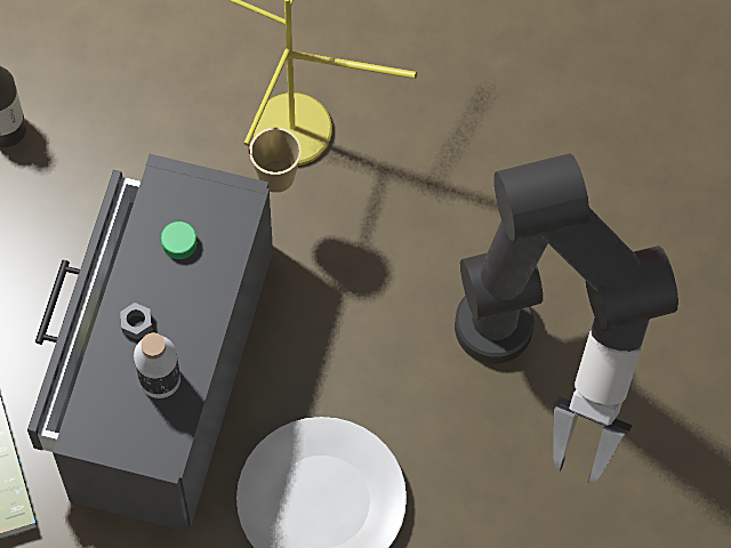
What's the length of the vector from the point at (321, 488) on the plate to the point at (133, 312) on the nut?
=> About 0.37 m, straight-line.
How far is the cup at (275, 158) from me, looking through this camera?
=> About 3.26 m.
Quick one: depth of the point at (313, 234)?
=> About 3.4 m.
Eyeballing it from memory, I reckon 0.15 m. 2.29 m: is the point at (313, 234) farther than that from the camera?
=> yes
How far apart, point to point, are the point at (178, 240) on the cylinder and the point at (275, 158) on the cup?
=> Looks like 0.21 m.
